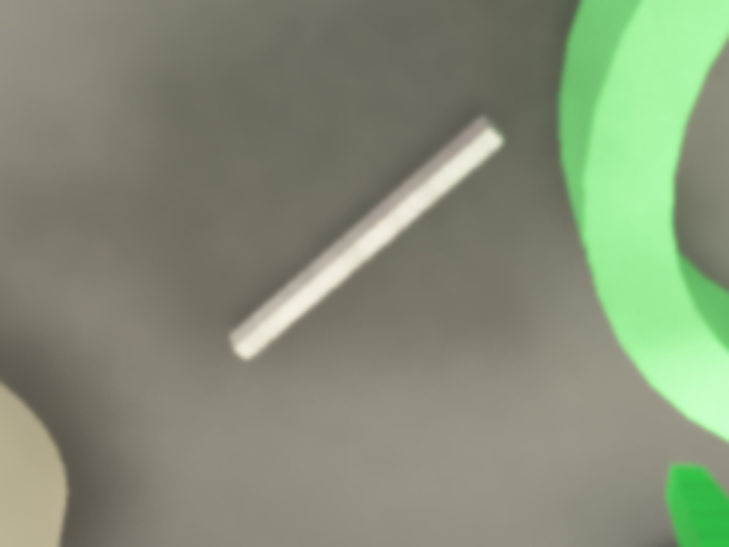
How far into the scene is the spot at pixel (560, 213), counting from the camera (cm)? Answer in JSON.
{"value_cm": 14}
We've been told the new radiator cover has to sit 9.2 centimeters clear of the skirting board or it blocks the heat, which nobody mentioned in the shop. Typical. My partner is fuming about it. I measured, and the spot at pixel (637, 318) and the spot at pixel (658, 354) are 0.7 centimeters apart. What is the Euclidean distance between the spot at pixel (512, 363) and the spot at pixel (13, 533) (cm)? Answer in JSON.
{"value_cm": 8.2}
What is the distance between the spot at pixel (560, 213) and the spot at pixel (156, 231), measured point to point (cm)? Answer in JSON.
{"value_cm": 6.2}
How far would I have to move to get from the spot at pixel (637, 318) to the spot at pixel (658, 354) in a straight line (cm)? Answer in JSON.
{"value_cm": 0.7}
